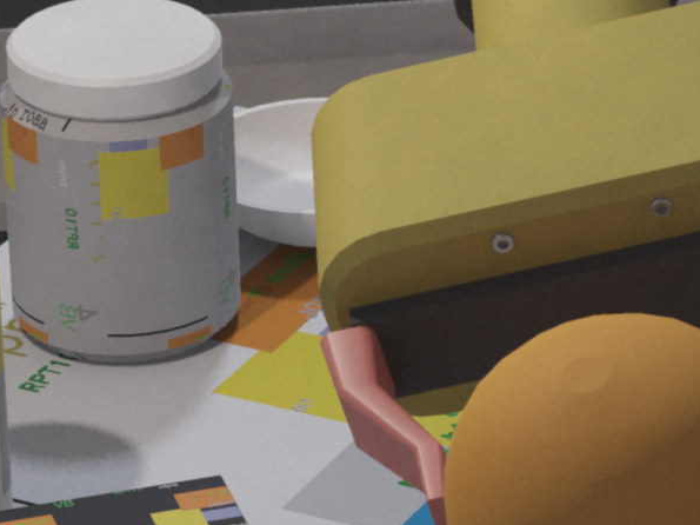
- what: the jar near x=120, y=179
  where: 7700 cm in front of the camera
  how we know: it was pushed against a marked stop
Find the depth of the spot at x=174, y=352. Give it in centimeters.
169.7 cm
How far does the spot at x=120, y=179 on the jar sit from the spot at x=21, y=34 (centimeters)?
6.3 cm
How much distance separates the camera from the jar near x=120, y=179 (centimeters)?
That 7700 cm doesn't fit this picture. I'd estimate 165.8 cm.
